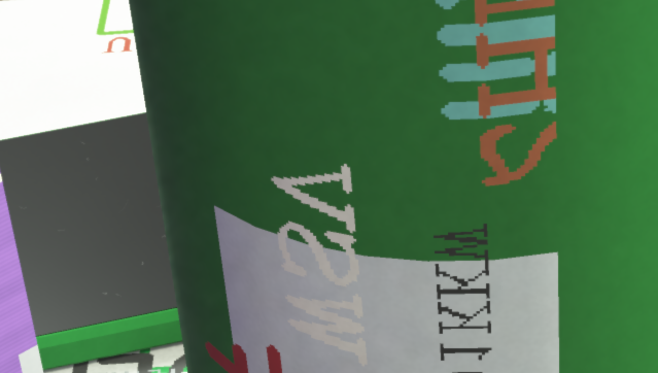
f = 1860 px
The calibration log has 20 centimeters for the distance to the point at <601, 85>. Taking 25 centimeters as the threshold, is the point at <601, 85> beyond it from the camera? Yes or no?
No
